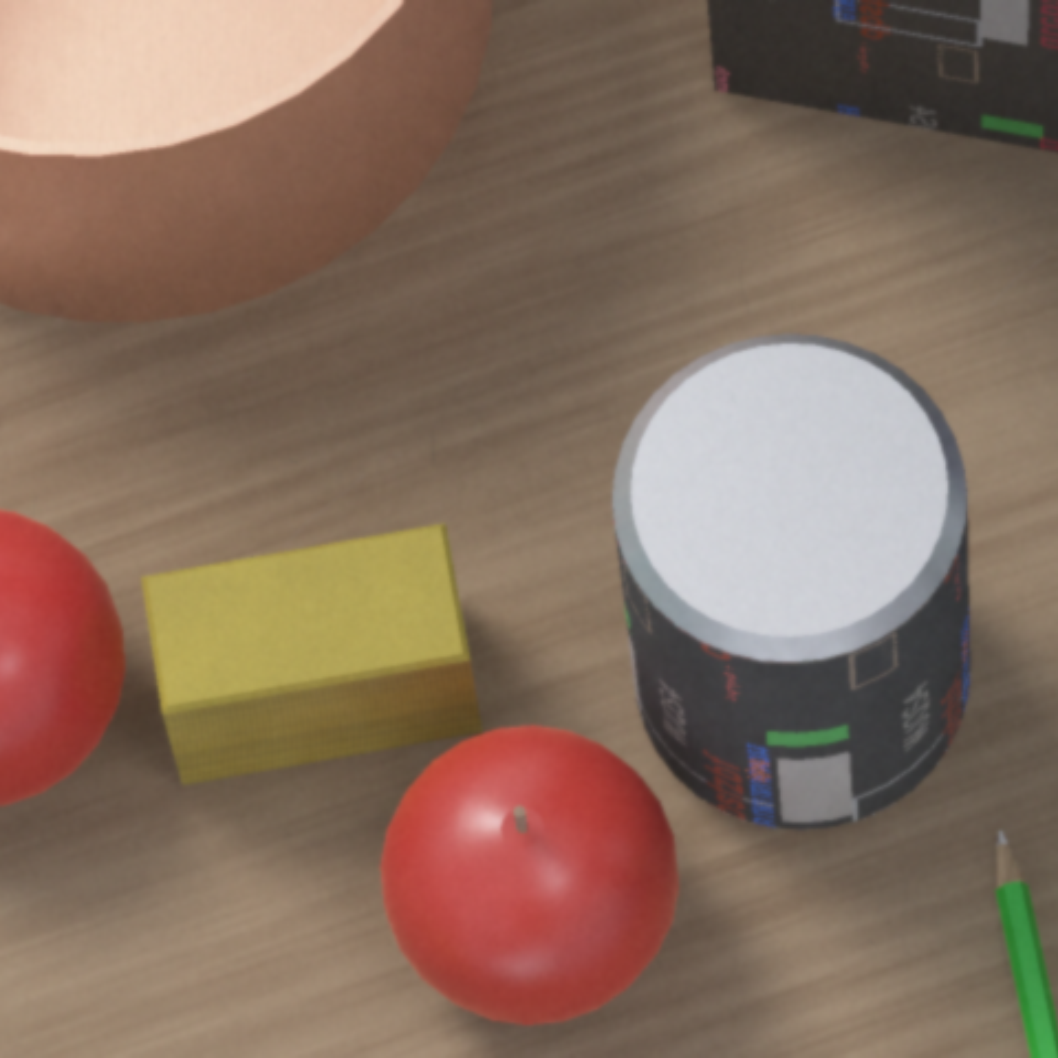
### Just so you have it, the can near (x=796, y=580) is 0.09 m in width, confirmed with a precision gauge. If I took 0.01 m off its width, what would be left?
That would be 0.08 m.

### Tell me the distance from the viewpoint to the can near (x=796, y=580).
That's 2.06 m.

